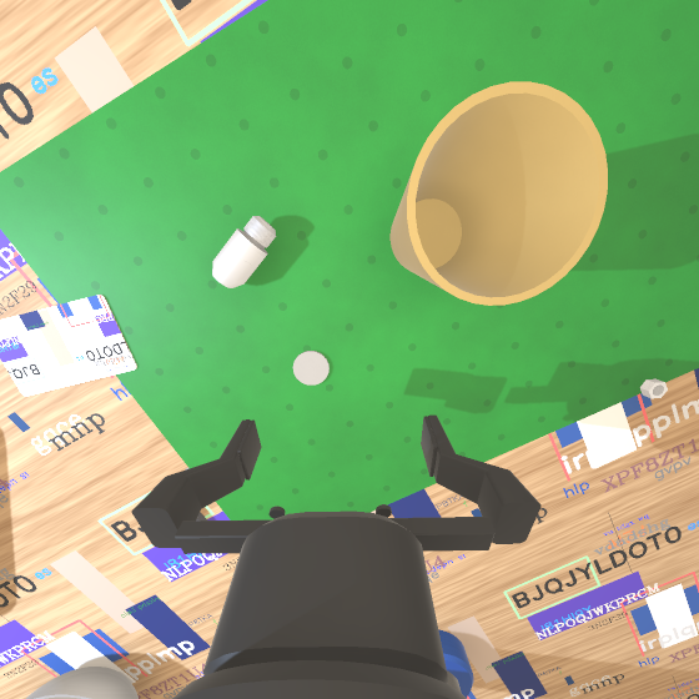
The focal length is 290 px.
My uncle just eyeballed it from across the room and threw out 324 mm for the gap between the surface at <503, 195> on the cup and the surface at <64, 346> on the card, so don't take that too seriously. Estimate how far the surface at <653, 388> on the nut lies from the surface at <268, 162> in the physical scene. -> ~312 mm
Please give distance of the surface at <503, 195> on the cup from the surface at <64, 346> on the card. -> 285 mm or so.
